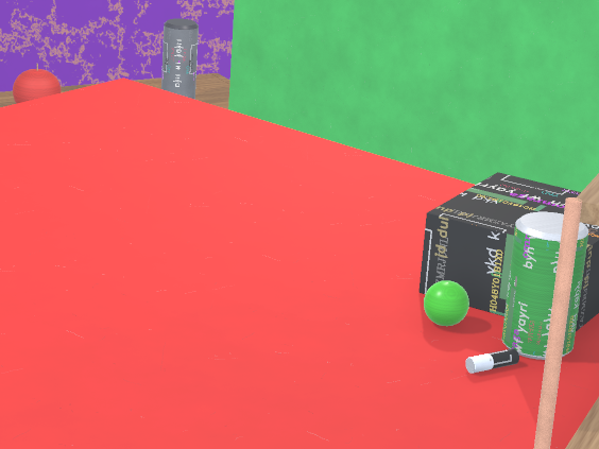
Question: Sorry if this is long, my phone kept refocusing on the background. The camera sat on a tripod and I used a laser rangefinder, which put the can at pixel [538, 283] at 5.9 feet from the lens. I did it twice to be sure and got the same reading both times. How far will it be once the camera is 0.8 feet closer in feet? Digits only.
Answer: 5.1

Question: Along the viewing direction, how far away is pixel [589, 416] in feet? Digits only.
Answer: 5.5

